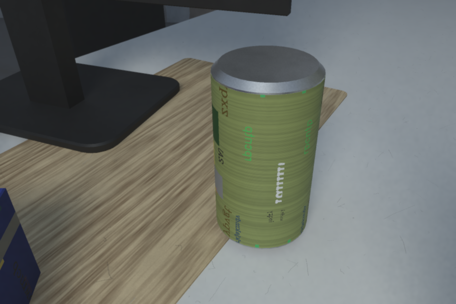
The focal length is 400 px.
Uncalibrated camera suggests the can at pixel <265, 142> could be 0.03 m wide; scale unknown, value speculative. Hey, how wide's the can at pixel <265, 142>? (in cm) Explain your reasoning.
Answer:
Distance ≈ 24.2 cm
Endpoints: (213, 147), (316, 147)
Apparent size = 316 − 213 = 103 px
True size = distance × apparent size ÷ focal length = 24.2 × 103 ÷ 400 = 6.2 cm
